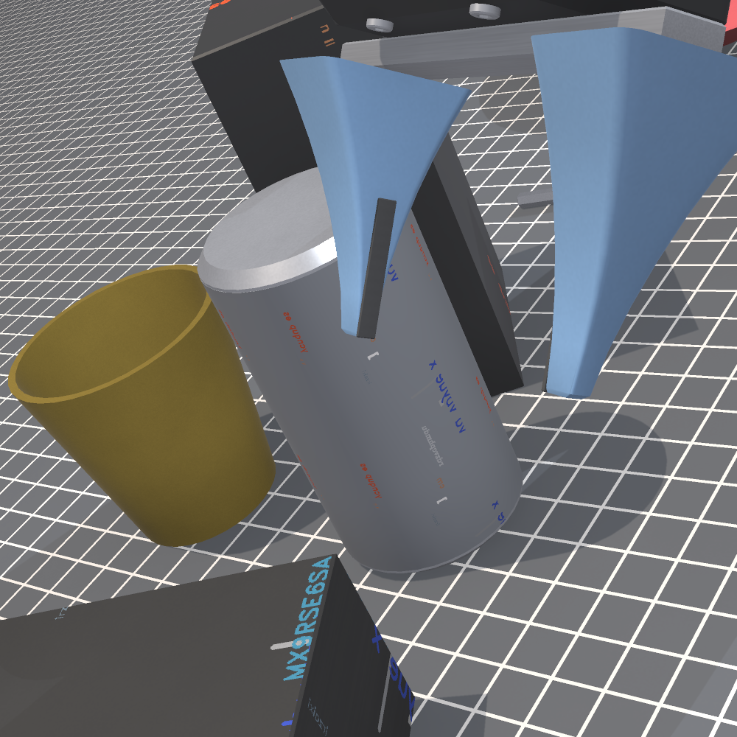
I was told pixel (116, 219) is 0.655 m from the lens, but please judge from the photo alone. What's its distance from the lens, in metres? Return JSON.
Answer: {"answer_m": 0.798}
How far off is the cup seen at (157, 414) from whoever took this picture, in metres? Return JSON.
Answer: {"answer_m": 0.441}
